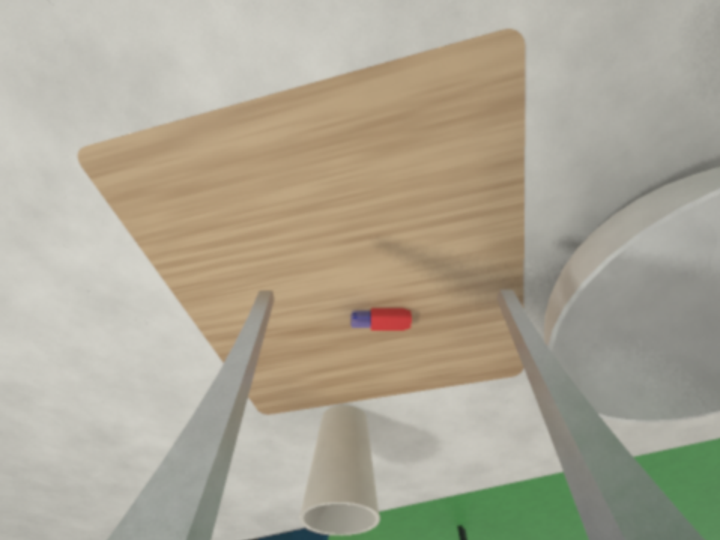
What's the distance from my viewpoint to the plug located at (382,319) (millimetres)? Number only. 272
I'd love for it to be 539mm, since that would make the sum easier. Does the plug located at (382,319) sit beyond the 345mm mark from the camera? nope
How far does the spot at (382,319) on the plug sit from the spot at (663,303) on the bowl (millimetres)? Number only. 214
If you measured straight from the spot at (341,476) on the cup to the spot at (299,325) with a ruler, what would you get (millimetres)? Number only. 127
